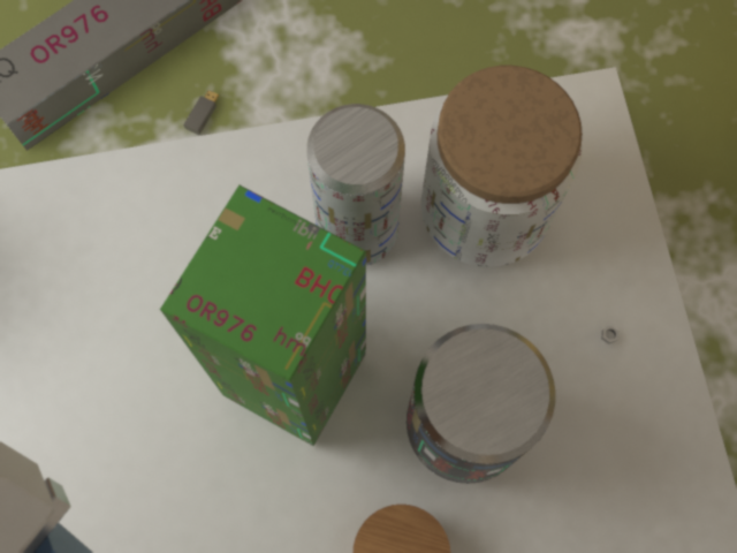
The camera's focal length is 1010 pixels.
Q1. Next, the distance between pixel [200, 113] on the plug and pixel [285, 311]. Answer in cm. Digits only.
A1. 28.8

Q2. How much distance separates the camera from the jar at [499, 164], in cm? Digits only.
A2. 54.8

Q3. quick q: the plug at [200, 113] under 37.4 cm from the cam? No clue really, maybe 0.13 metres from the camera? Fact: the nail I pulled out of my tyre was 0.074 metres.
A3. No.

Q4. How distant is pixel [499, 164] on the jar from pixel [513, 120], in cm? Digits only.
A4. 2.7

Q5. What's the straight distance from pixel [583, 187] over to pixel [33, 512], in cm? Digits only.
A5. 48.5

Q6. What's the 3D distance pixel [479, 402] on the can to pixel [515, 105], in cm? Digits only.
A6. 16.6

